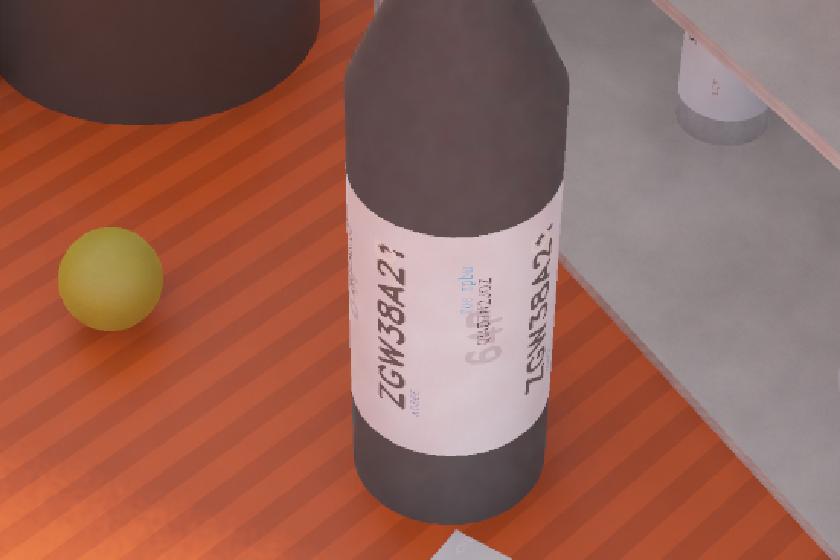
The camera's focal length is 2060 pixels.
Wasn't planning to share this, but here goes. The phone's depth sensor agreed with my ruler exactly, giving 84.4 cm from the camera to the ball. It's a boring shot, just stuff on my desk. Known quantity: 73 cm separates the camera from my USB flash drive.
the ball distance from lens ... 84.4 cm
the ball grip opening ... 4.2 cm
